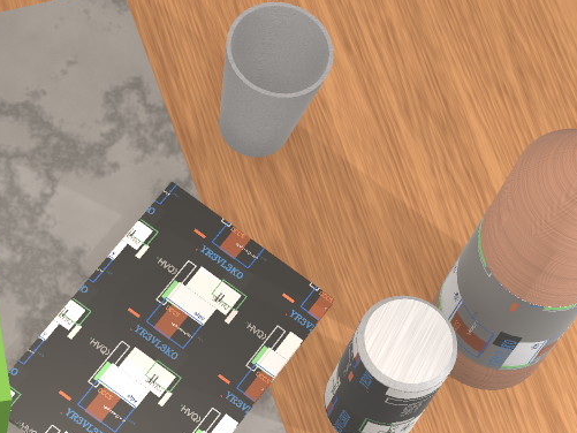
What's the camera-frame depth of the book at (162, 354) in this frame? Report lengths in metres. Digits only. 1.44
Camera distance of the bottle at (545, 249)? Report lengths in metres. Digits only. 1.28
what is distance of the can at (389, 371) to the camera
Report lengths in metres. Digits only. 1.34
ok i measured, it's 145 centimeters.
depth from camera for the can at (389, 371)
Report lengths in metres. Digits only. 1.45
